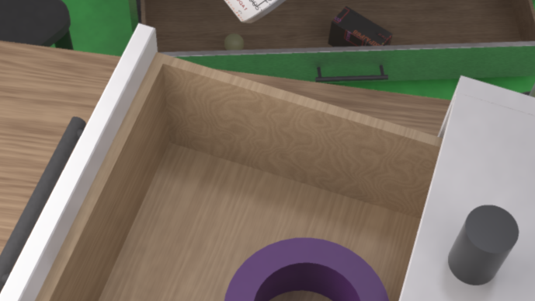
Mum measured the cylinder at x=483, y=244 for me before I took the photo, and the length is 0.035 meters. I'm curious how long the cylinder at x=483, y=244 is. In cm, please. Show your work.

Physical size ≈ 3.5 cm (as stated)
There's nothing to calculate: the length is 3.5 cm.
